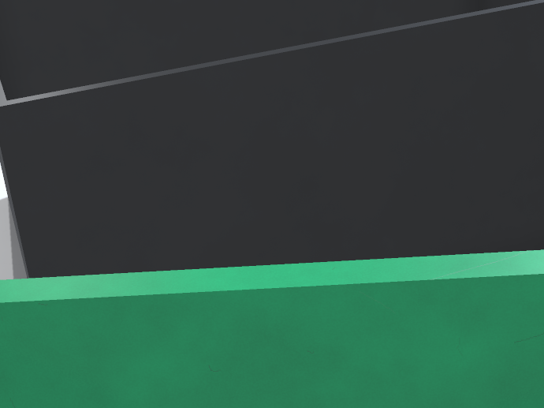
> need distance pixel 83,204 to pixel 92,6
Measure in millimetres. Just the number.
401
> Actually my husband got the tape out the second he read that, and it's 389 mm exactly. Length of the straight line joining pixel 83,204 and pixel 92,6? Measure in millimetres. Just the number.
389
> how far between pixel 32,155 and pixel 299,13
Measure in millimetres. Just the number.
501
